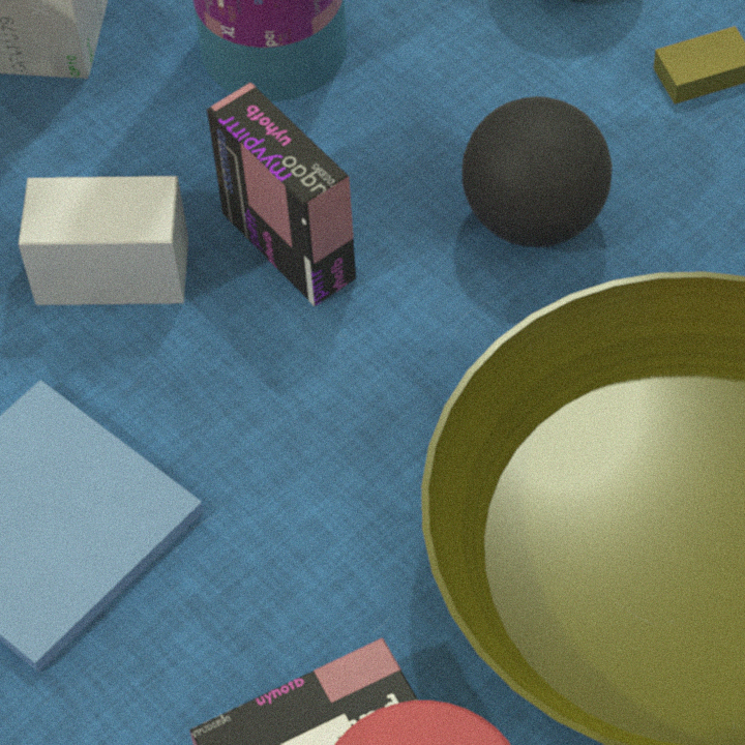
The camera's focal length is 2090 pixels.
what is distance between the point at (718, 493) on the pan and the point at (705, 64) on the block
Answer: 245 millimetres
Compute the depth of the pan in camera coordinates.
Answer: 927 millimetres
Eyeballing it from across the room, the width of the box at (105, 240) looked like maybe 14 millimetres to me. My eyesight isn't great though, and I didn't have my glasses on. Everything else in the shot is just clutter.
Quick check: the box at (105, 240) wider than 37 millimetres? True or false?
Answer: True
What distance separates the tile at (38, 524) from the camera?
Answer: 919 millimetres
